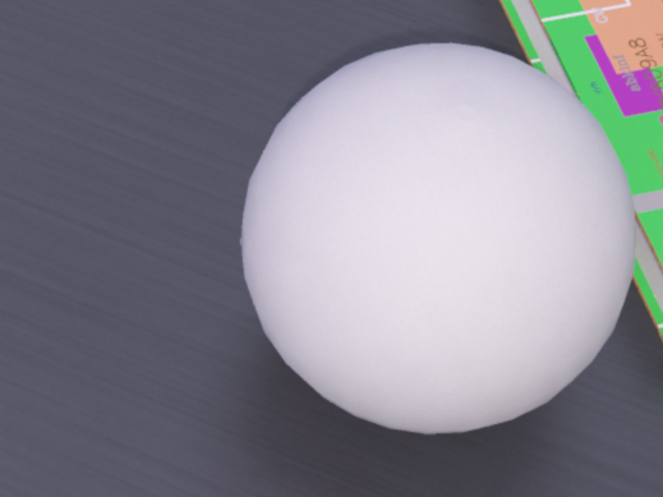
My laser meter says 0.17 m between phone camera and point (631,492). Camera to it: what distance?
That's 0.17 m.

